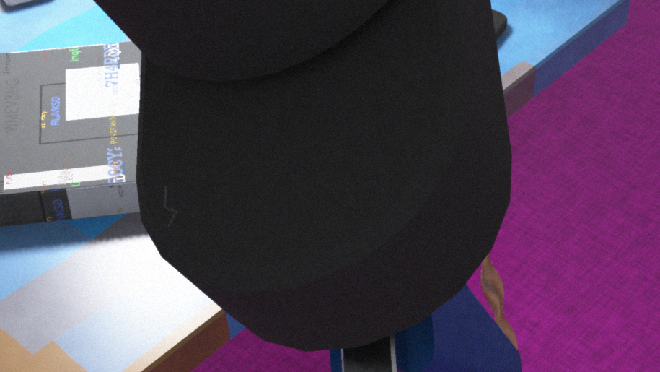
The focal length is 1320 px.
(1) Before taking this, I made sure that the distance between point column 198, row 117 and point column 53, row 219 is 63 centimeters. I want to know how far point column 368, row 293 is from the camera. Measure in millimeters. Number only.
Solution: 178
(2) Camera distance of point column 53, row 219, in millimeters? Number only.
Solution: 805
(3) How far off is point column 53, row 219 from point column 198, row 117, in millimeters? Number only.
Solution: 630
